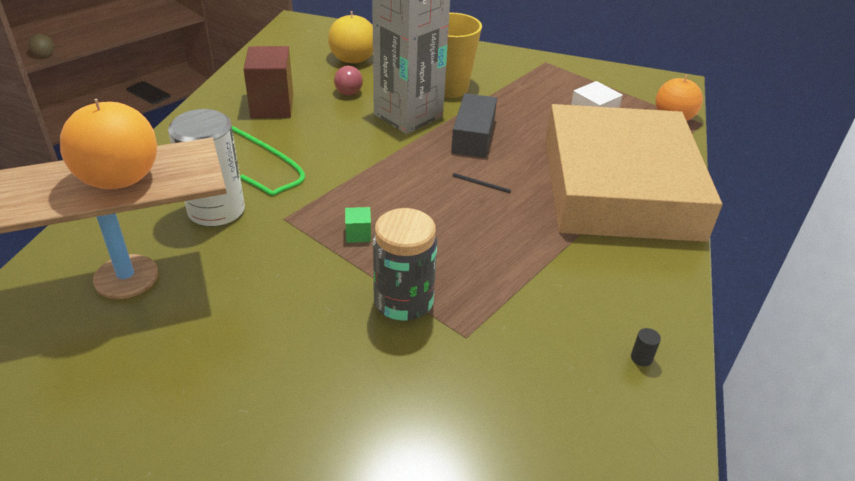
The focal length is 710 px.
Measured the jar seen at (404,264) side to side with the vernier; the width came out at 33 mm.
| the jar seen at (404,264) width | 33 mm |
